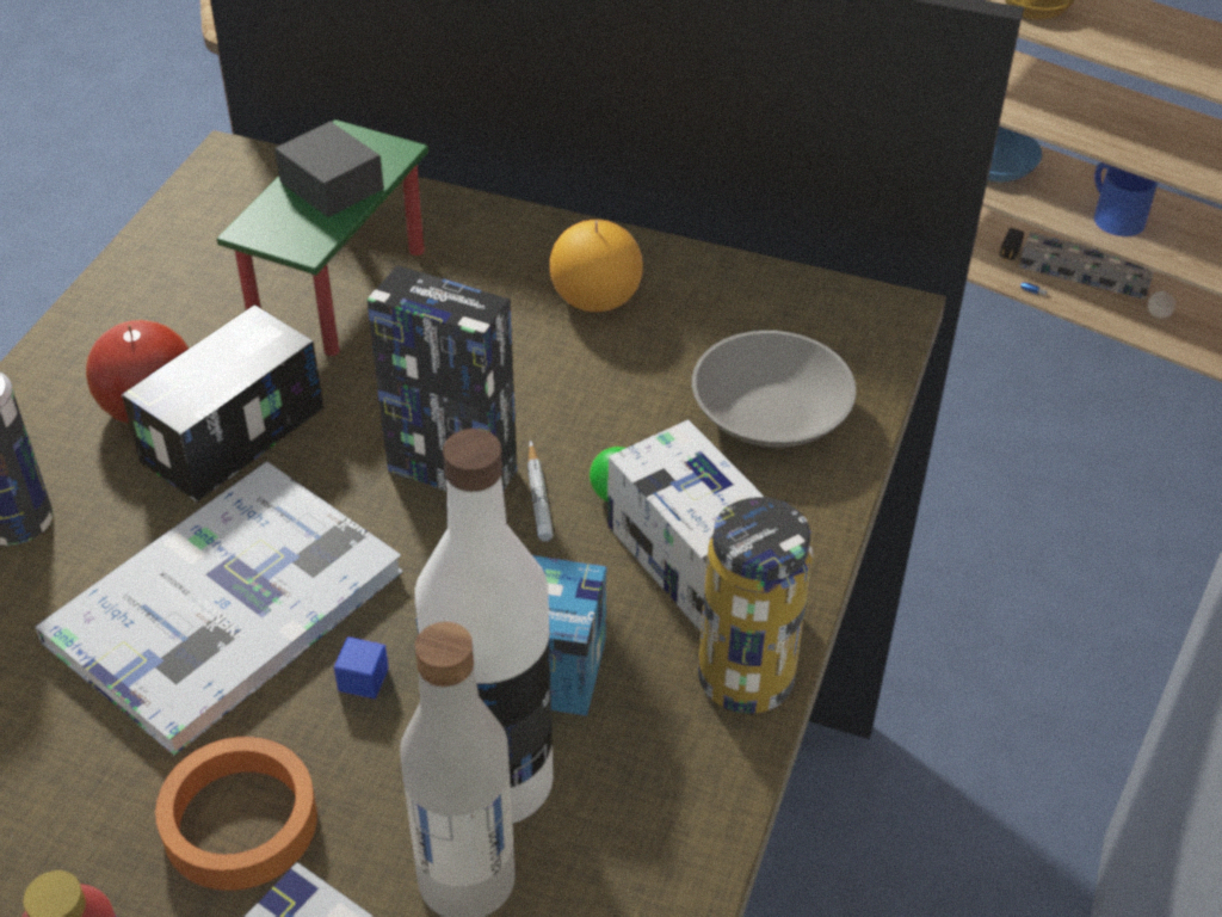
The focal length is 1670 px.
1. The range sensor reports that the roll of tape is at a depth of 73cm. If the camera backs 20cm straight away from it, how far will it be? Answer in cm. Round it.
93cm
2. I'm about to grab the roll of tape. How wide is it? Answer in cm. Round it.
7cm
